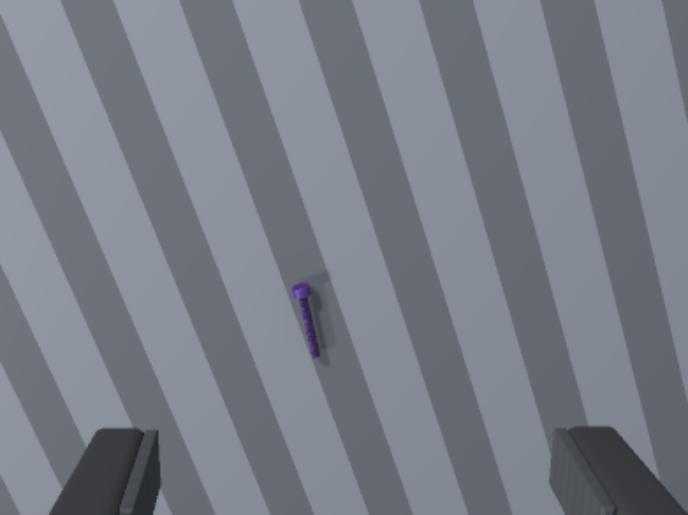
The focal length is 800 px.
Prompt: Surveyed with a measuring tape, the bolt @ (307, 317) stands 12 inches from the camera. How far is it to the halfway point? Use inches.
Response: 6

